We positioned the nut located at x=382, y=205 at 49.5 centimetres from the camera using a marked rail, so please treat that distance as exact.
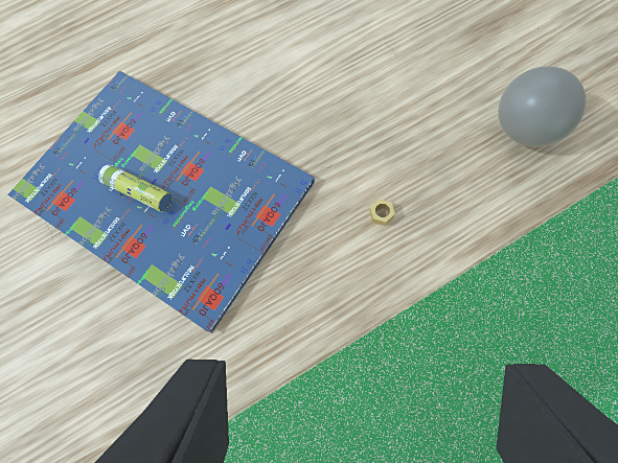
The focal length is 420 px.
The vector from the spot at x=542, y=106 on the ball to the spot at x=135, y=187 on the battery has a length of 46.2 centimetres.
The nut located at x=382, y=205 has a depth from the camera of 49.5 centimetres.
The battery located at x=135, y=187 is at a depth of 49 centimetres.
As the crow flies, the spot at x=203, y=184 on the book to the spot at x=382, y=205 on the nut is 21.8 centimetres.
